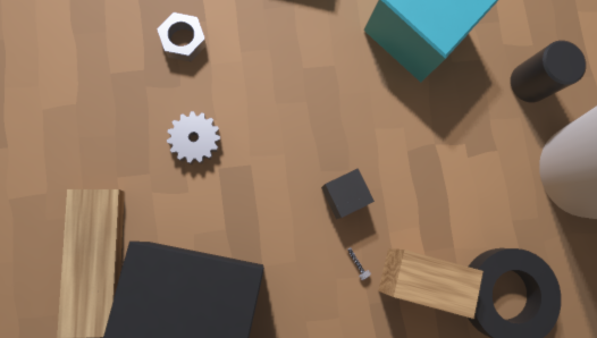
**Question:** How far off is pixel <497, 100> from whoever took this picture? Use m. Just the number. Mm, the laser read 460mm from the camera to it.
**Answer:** 0.46

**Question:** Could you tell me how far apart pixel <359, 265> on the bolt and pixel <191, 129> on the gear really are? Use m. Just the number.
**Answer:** 0.167

